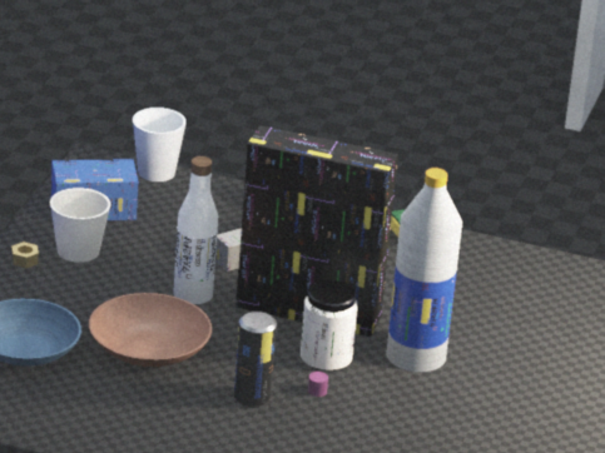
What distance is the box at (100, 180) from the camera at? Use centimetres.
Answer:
483
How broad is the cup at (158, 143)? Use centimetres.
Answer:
7
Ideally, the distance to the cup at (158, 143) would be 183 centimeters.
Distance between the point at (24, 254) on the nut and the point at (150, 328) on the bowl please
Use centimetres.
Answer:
26
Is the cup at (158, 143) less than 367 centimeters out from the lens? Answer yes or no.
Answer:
no
